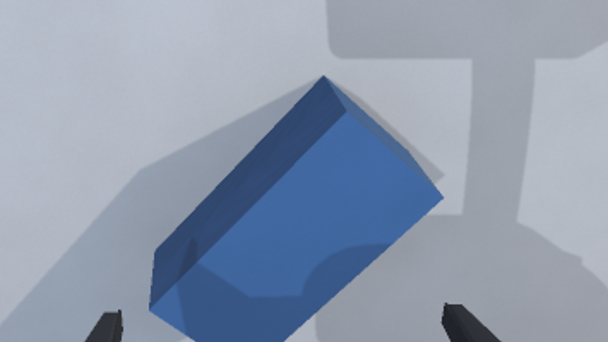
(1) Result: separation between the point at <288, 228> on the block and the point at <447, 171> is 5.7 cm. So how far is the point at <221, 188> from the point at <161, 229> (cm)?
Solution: 2.3 cm
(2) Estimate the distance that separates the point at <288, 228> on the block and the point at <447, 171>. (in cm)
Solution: 5.7 cm
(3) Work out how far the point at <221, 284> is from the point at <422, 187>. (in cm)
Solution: 5.4 cm
